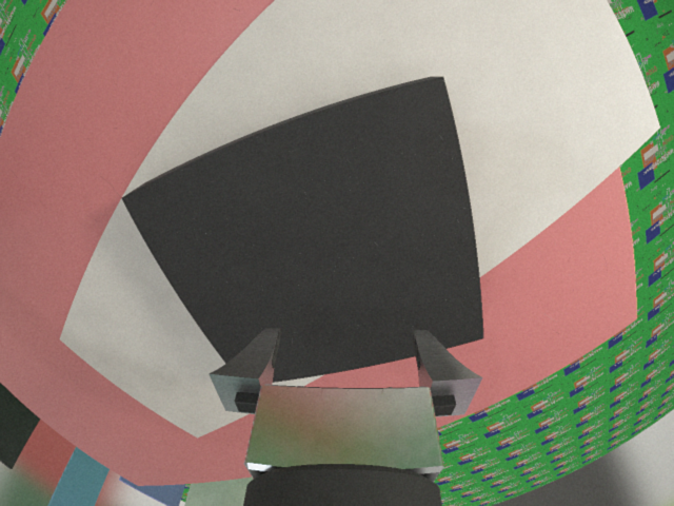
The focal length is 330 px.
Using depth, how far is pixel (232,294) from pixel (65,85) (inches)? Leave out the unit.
8.4
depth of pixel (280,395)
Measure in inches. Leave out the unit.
4.4
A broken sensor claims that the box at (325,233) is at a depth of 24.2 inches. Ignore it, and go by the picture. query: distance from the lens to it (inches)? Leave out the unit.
7.5
